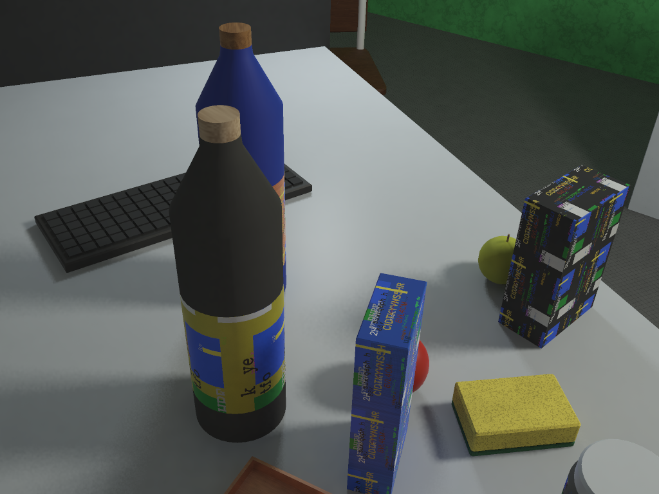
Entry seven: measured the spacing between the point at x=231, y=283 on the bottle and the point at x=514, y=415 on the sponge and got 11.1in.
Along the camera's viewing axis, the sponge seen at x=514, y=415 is 23.9in out.
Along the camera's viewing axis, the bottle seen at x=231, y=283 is 20.1in out.
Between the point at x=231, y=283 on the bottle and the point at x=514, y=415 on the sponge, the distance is 11.1in.
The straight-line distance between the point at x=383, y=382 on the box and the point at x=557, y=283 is 10.3in.
